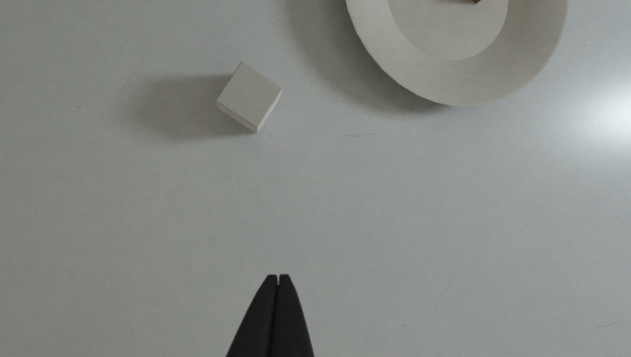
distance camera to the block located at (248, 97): 8.7 inches
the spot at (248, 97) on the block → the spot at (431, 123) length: 5.8 inches
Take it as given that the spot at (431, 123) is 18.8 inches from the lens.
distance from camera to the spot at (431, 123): 18.8 inches
